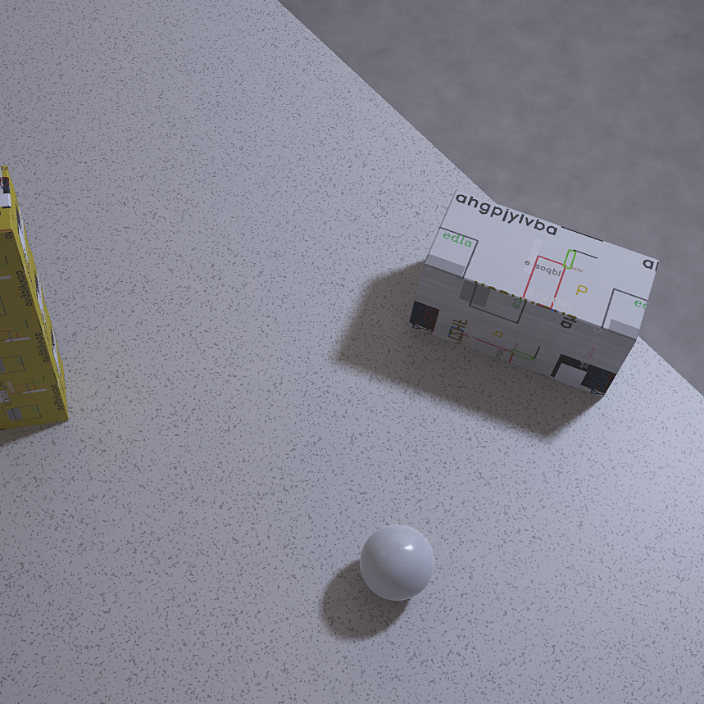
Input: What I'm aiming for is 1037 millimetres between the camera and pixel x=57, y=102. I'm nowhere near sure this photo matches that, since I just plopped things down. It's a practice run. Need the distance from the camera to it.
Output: About 748 millimetres
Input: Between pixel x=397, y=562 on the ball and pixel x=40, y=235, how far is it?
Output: About 317 millimetres
